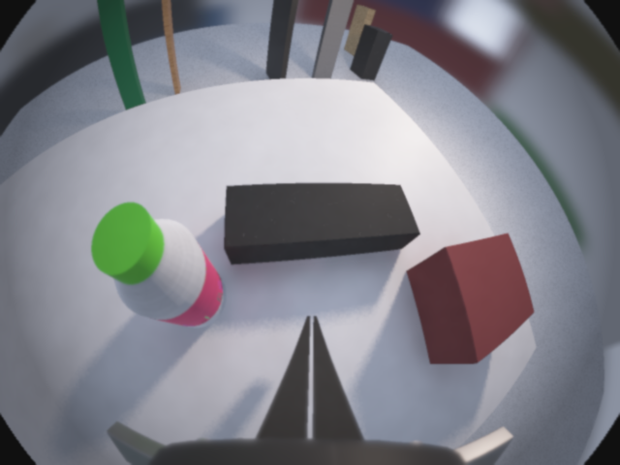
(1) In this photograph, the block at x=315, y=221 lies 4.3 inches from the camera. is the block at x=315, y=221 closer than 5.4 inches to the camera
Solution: yes
